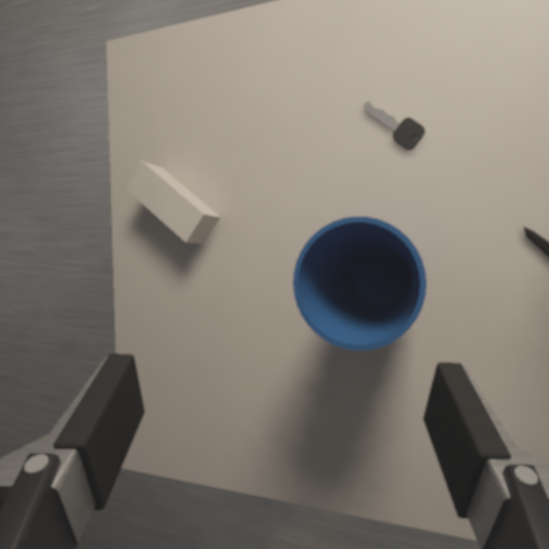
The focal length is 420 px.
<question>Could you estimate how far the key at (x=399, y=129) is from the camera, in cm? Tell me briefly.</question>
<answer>The camera is separated from the key at (x=399, y=129) by 29.6 centimetres.</answer>
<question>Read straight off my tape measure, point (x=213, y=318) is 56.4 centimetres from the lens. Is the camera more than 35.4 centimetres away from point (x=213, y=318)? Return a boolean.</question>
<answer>True</answer>
